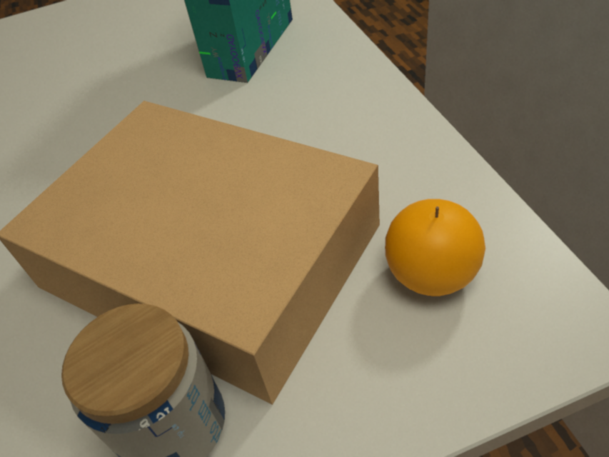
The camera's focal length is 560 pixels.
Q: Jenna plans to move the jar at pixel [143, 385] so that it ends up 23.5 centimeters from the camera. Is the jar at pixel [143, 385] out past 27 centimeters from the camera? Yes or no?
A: yes
